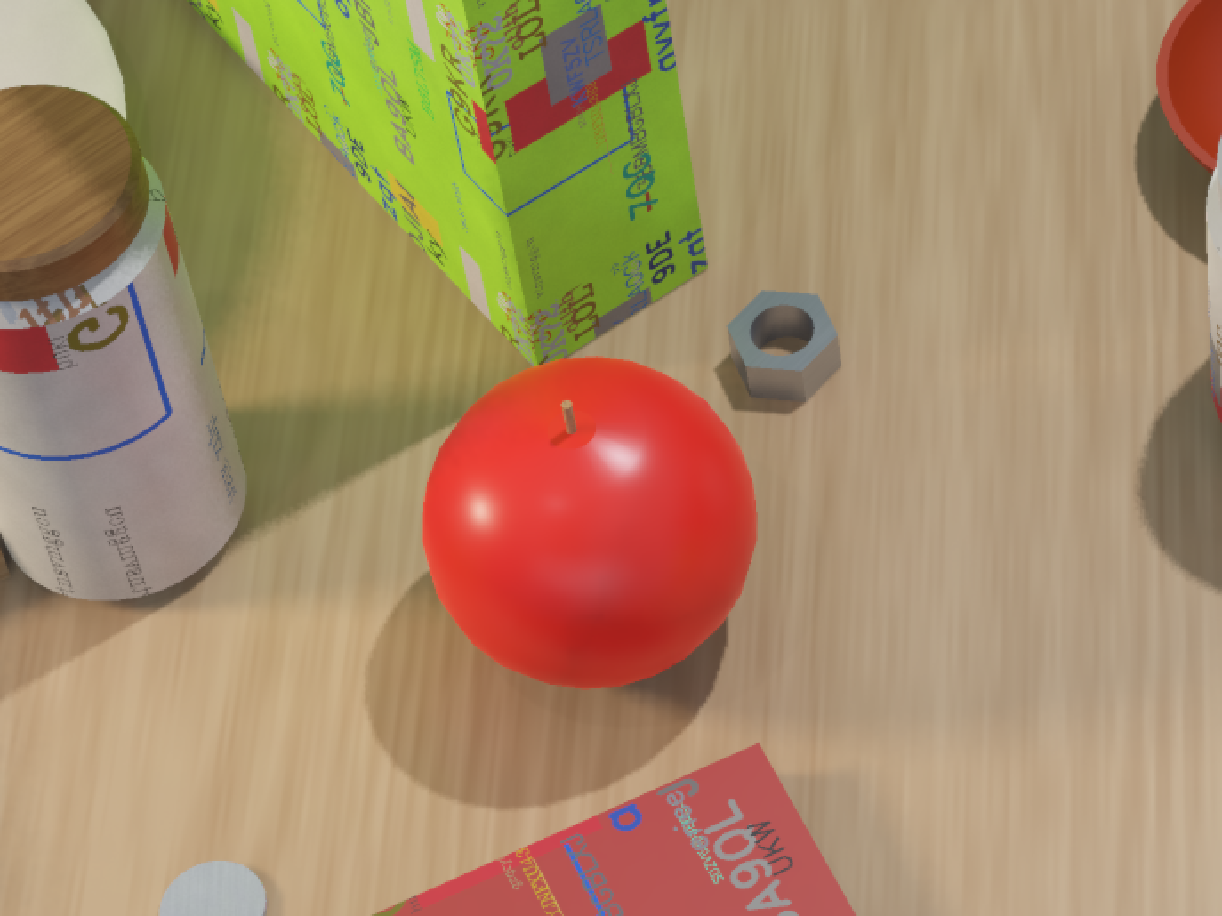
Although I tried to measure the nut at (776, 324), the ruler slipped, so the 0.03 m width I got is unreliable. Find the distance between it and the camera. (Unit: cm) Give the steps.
True size ≈ 2.8 cm
Endpoints: (730, 345), (838, 345)
Size in pixels = 838 − 730 = 108 px
Focal length ≈ 4710 px
Distance = focal length × true size / size in pixels = 4710 × 2.8 / 108 = 122.1 cm
